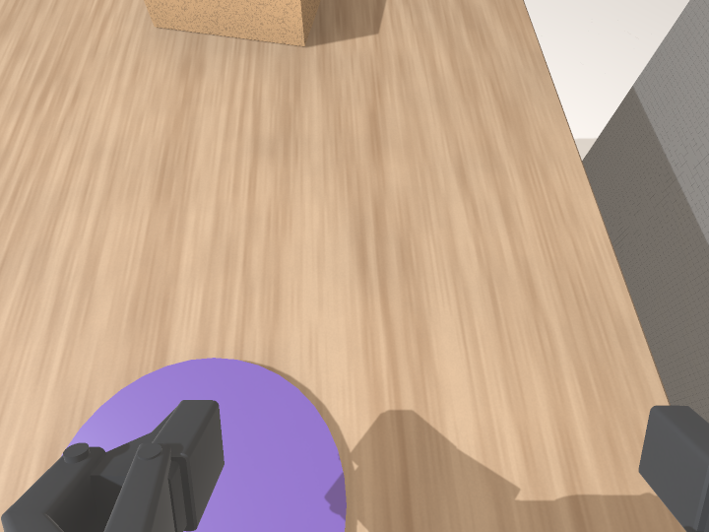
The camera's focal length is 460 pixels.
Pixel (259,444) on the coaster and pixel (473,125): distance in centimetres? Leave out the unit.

17.9

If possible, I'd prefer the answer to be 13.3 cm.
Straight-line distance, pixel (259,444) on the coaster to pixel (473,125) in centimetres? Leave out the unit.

17.9

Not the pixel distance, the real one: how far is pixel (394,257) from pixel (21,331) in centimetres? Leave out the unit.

15.1

